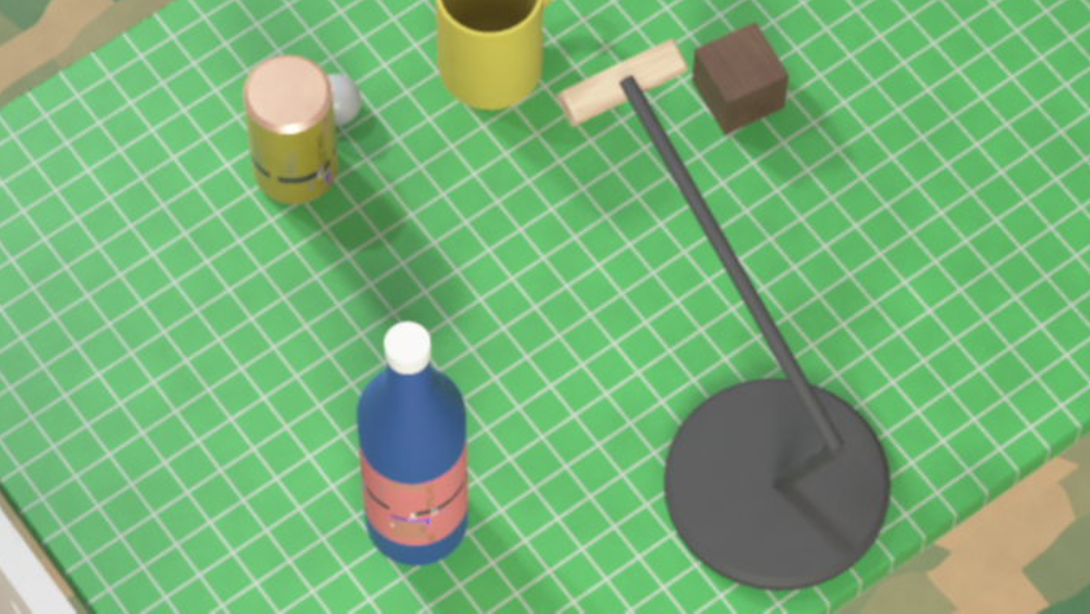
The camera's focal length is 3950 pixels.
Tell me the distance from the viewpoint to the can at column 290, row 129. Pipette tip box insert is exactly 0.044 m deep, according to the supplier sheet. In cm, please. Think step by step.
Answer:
Physical size ≈ 6.4 cm
Edge pixels: (248, 132), (334, 125)
Size in pixels = √((334 - 248)² + (132 - 125)²) = 86 px
Distance from the camera = focal length × physical size / size in pixels = 3950 × 6.4 / 86 = 294.0 cm
